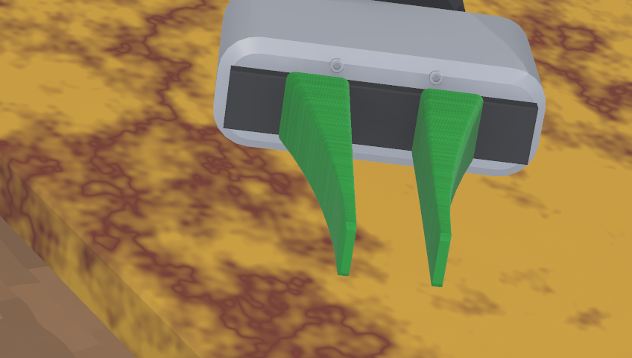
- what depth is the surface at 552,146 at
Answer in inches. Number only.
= 38.3
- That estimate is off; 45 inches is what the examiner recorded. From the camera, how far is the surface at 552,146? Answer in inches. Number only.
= 45
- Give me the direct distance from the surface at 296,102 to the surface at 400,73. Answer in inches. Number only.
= 1.9
